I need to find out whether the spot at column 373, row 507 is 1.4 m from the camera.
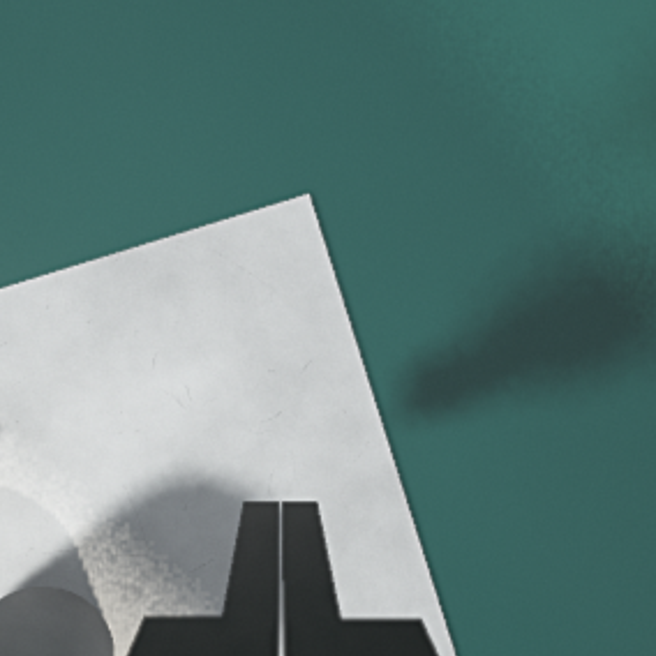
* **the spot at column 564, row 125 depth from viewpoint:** 0.257 m
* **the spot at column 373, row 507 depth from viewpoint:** 0.209 m
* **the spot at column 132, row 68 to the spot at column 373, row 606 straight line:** 0.267 m
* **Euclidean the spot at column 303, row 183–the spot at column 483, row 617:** 0.224 m
